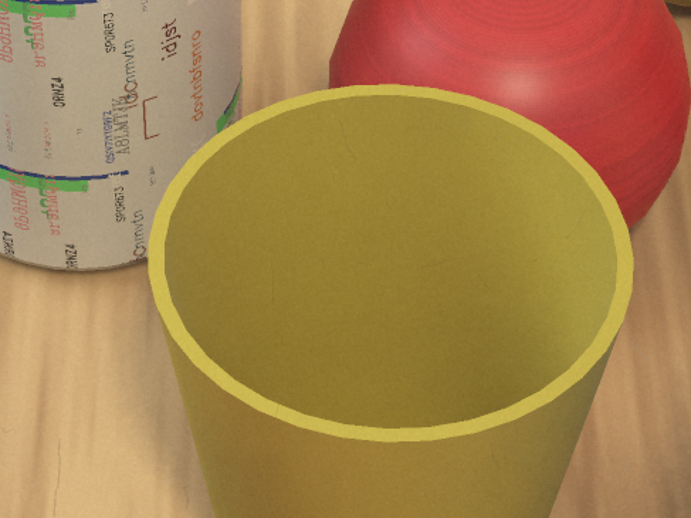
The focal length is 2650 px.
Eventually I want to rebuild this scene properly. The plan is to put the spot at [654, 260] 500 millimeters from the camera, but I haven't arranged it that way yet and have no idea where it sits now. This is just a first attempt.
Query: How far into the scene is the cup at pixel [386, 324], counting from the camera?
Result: About 560 millimeters
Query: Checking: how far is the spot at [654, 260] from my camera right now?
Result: About 619 millimeters
